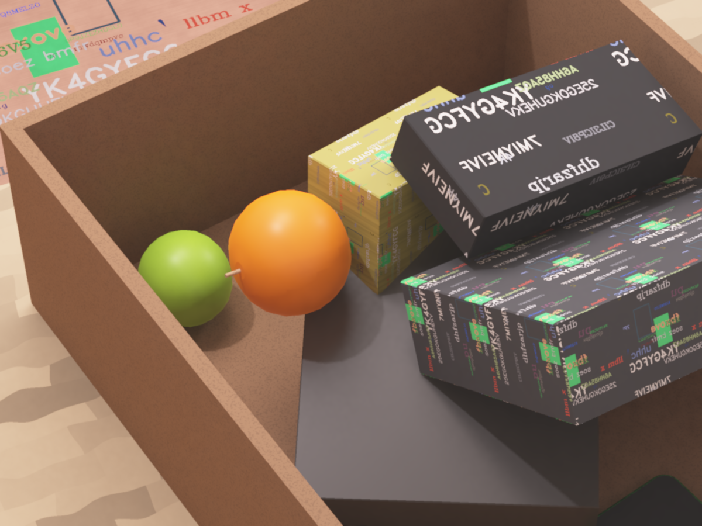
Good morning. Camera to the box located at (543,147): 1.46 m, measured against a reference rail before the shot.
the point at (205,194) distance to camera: 1.64 m
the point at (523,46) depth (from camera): 1.72 m
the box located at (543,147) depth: 1.46 m
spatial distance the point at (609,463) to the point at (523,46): 0.37 m
